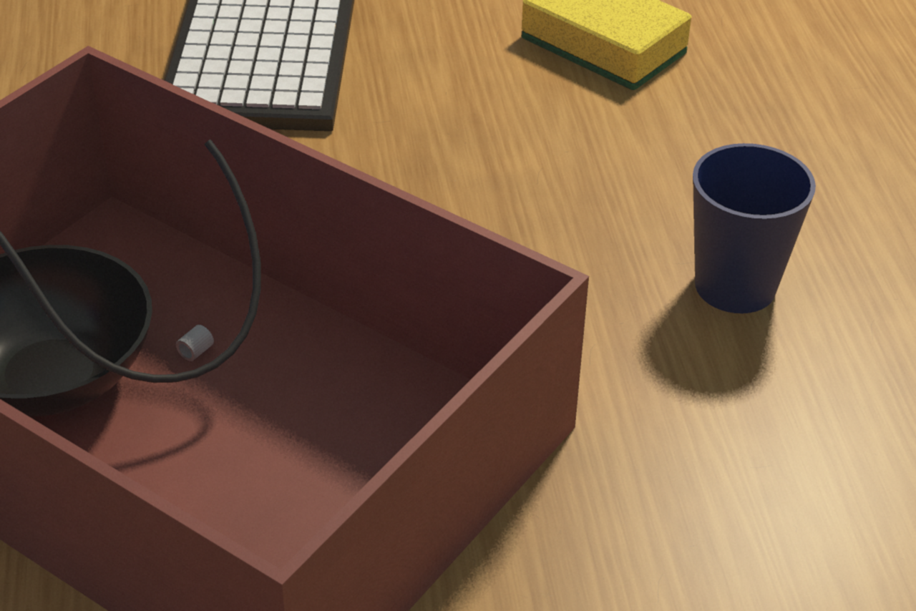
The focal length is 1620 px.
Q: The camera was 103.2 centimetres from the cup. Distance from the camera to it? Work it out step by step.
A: Depth ≈ 103.2 cm (from the question)
There's nothing to calculate: the depth is 103.2 cm.
